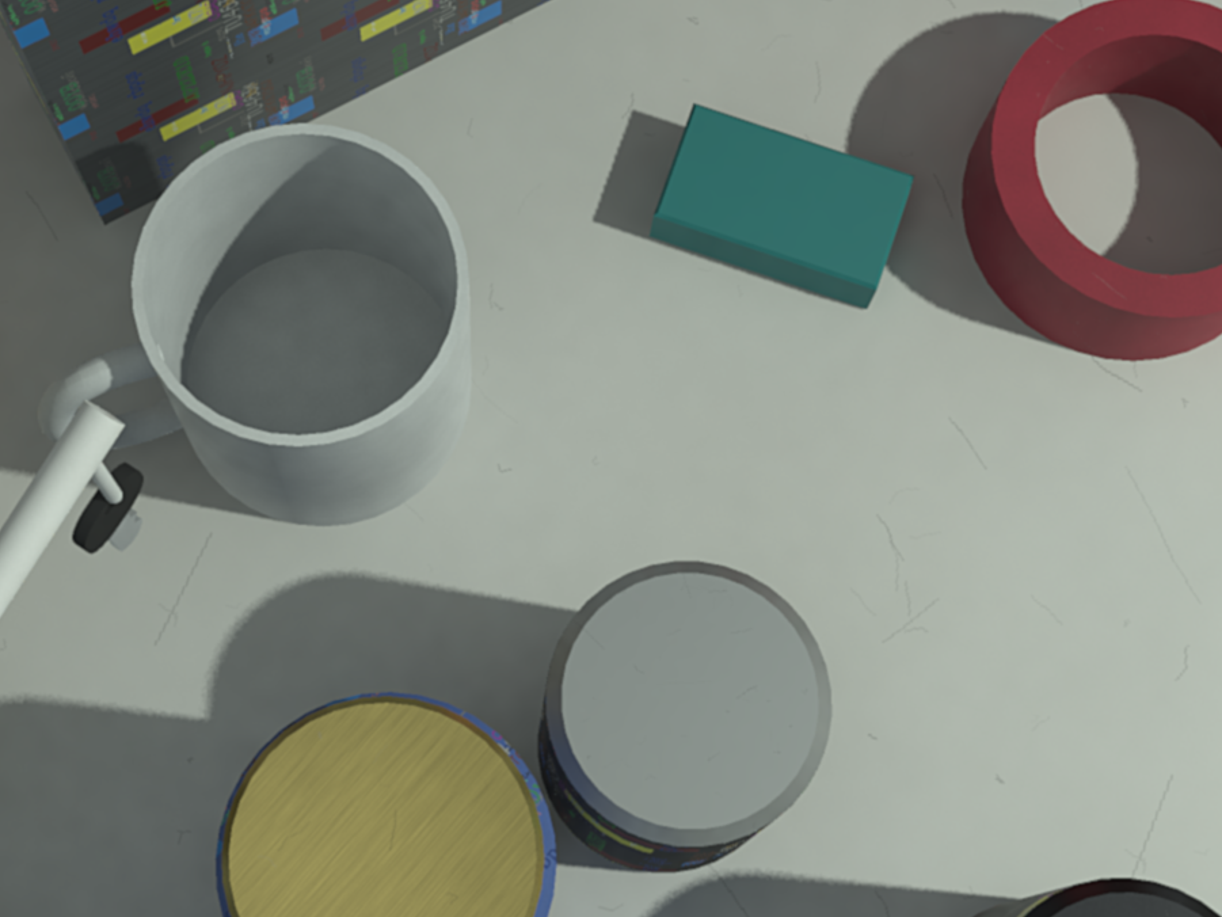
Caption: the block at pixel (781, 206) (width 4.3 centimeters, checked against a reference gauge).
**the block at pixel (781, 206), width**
4.3 centimeters.

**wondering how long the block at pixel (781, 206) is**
Roughly 7.1 centimeters.

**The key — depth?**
Roughly 53.1 centimeters.

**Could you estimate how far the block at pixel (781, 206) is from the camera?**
Roughly 75.9 centimeters.

